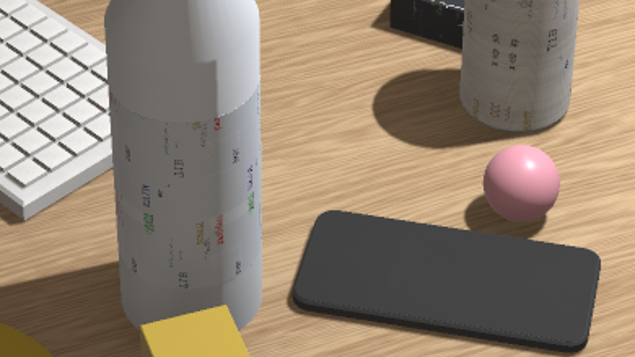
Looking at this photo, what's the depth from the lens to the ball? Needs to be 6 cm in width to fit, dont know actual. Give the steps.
Actual size ≈ 4.1 cm
Opposite edges: (484, 183), (559, 183)
Apparent size = 559 - 484 = 75 px
Focal length ≈ 2230 px
Depth = focal length · actual size / apparent size = 2230 · 4.1 / 75 = 121.9 cm
